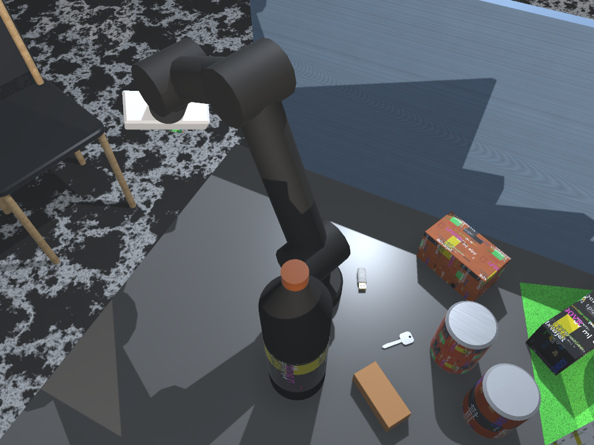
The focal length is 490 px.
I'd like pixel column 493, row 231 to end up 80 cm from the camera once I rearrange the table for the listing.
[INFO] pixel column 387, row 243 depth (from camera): 90.6 cm
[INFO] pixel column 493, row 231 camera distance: 108.1 cm
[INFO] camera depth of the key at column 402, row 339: 79.4 cm
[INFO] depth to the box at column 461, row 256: 79.7 cm
